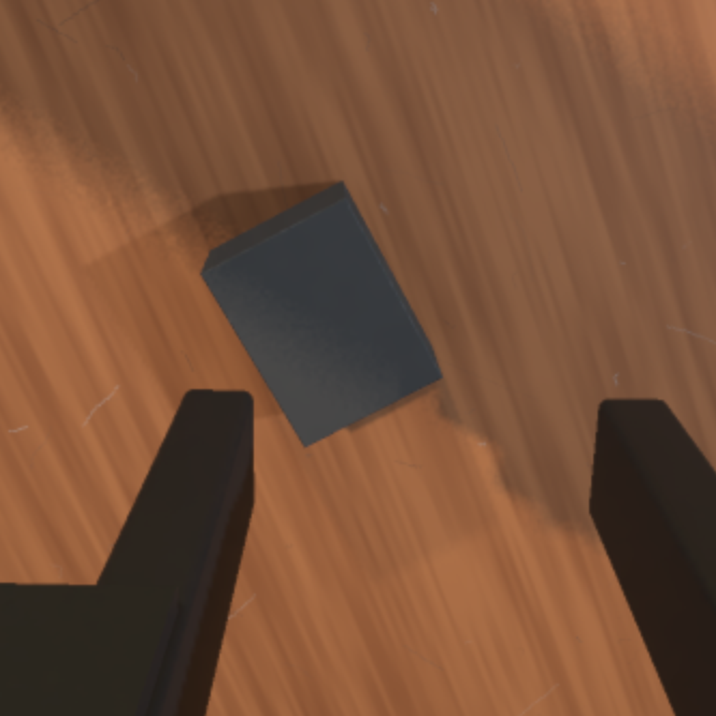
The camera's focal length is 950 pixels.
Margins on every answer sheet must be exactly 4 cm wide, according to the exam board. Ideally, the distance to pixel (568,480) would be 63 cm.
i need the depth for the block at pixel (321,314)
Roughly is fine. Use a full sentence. Measured from the camera, the block at pixel (321,314) is 22 cm away.
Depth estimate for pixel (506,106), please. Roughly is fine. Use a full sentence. Along the camera's viewing axis, pixel (506,106) is 23 cm out.
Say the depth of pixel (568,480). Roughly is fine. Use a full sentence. Measured from the camera, pixel (568,480) is 27 cm away.
